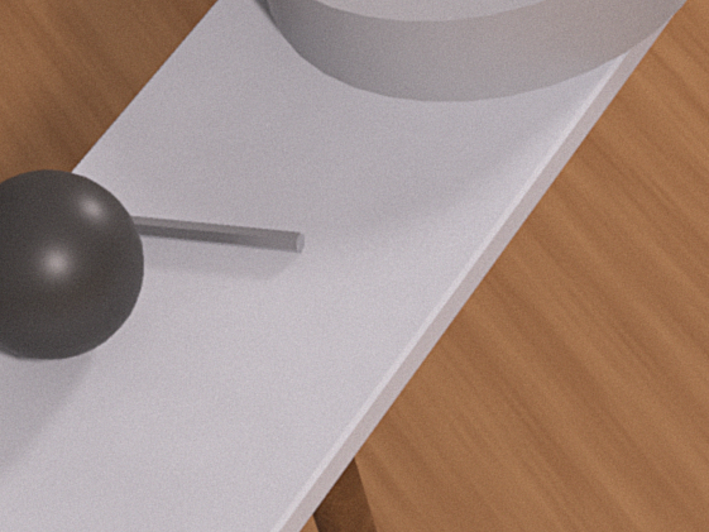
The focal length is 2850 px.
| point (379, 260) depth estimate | 61 cm |
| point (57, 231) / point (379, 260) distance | 7 cm |
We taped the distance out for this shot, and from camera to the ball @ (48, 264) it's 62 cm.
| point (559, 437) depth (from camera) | 91 cm |
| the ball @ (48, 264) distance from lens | 62 cm |
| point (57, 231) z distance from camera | 62 cm |
